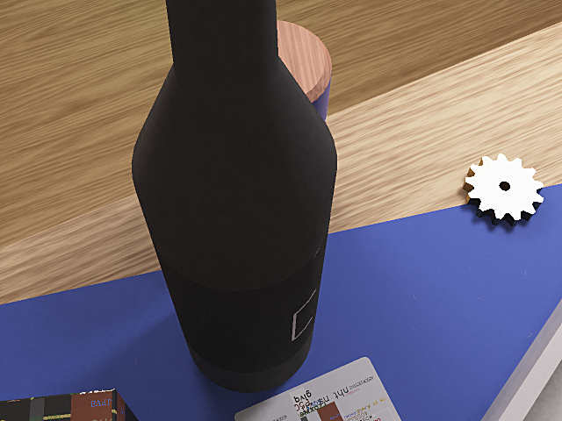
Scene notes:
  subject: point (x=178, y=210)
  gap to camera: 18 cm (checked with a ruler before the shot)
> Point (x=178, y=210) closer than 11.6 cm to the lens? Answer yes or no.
No
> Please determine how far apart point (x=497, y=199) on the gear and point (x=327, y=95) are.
Around 11.9 cm
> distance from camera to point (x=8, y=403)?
Around 17.4 cm
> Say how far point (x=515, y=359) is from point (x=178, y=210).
Around 20.4 cm
